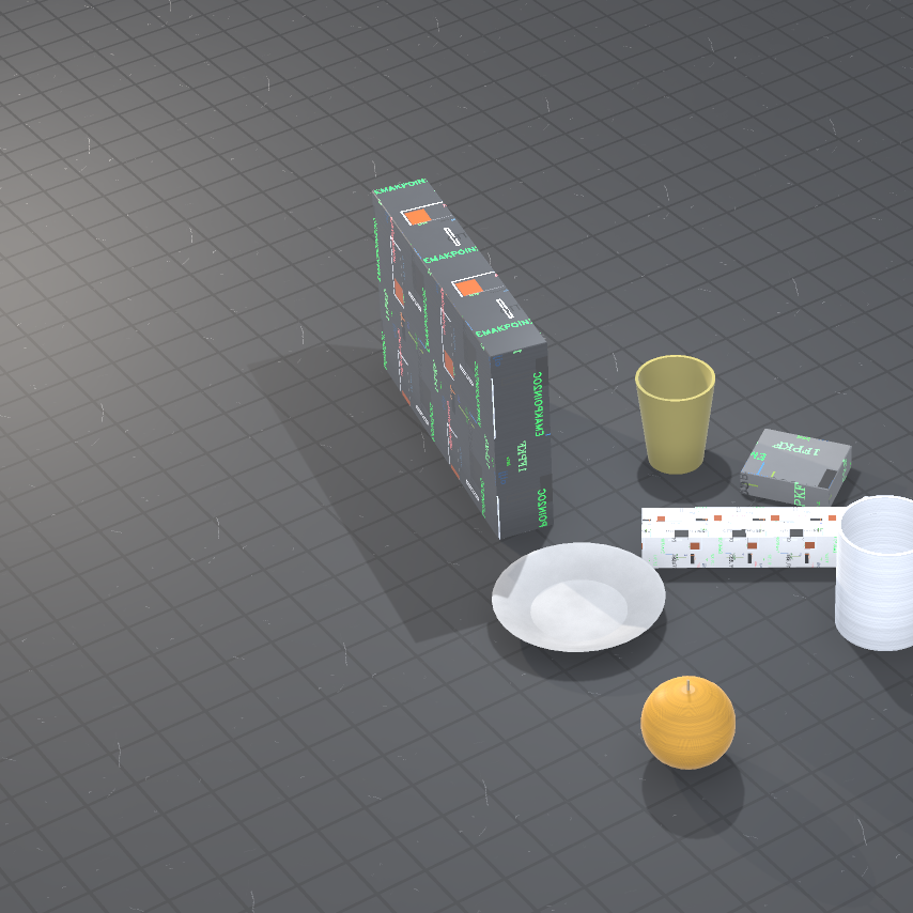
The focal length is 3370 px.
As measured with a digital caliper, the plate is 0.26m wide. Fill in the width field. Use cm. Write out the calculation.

Real size ≈ 26.0 cm (as stated)
Answer: 26.0 cm
